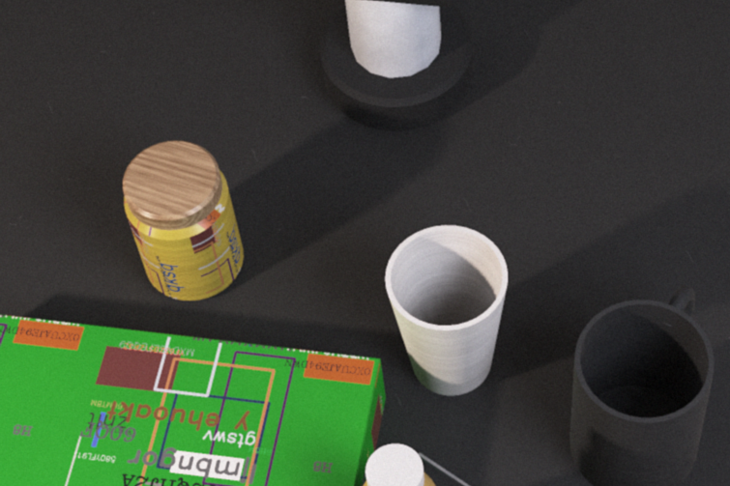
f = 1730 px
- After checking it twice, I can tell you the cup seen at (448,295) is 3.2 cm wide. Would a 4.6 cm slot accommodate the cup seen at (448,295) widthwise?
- yes
